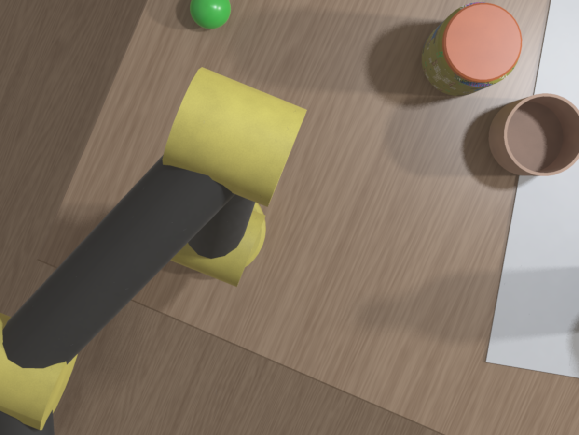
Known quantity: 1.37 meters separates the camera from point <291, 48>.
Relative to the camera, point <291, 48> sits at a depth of 1.37 meters.
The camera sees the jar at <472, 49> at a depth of 1.2 meters.
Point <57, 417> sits 2.27 meters from the camera.
